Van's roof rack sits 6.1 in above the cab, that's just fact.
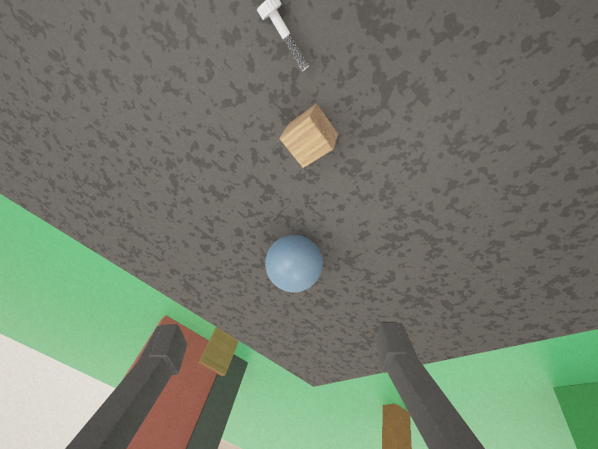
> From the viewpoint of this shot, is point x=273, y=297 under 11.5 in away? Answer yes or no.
no
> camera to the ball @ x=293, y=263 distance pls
10.5 in
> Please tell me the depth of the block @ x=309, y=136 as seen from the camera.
8.1 in
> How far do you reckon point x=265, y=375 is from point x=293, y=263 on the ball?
93 in
